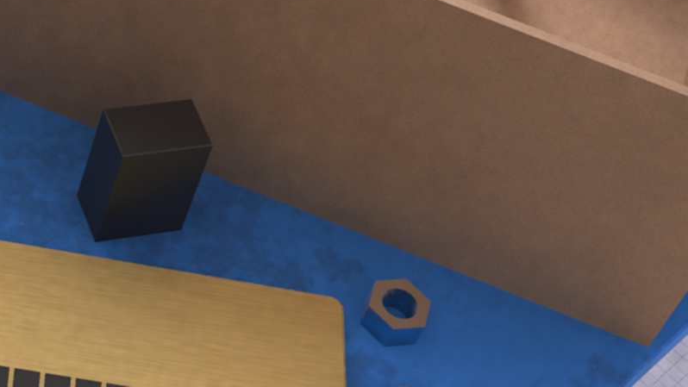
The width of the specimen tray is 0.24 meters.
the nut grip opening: 0.04 meters
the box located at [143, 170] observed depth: 1.27 meters
